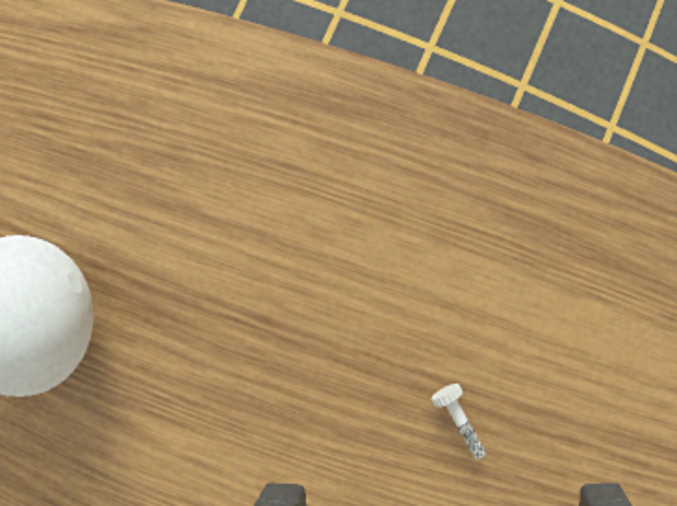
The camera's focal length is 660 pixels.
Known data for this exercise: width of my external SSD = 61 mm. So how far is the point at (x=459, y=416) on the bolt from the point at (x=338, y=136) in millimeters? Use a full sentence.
The distance from the point at (x=459, y=416) on the bolt to the point at (x=338, y=136) is 94 millimetres.
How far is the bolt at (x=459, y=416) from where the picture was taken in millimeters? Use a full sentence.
The z-distance from the camera to the bolt at (x=459, y=416) is 194 millimetres.
